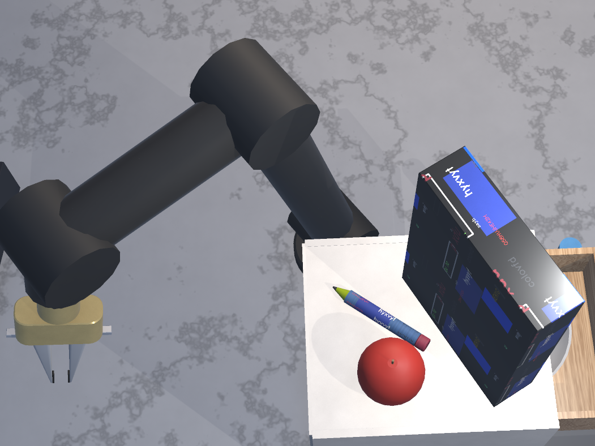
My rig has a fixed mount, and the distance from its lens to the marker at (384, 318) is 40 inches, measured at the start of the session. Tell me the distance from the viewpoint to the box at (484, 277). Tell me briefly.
32.2 inches from the camera.
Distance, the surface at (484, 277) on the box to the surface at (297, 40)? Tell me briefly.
33.8 inches
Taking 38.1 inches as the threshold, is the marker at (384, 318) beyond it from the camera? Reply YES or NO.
YES.
